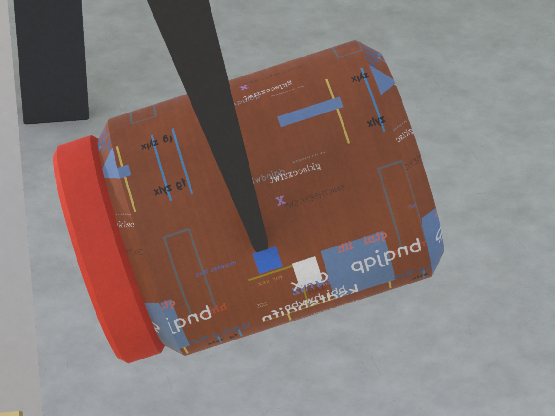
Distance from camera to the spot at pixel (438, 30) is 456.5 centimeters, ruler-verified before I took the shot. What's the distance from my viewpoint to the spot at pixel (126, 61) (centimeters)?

442.5 centimeters

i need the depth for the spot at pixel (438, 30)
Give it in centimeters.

456.5 centimeters

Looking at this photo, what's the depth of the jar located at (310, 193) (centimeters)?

69 centimeters

